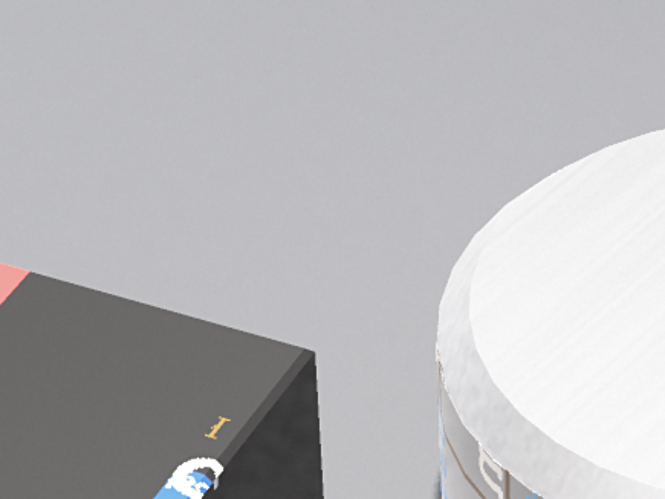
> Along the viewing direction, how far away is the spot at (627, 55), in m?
Approximately 0.598m.
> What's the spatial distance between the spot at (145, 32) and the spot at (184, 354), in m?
Approximately 0.184m.
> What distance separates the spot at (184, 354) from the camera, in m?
Approximately 0.43m.
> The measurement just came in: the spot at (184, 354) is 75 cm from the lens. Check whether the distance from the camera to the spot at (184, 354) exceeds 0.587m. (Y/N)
Y.
